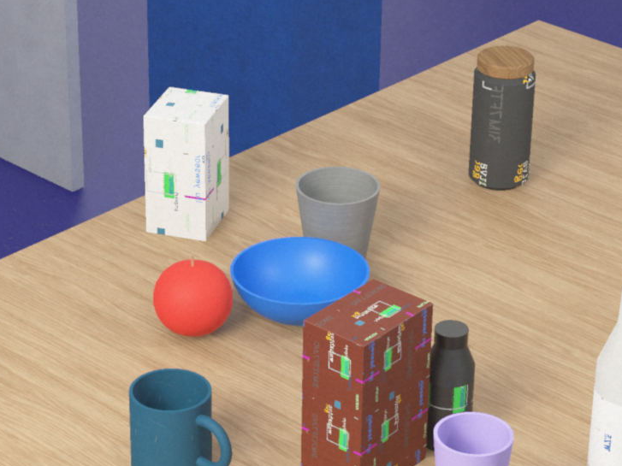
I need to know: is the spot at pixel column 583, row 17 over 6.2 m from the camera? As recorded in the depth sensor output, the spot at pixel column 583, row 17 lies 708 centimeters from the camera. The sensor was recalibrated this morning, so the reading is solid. yes
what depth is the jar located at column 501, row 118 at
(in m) 3.22 m
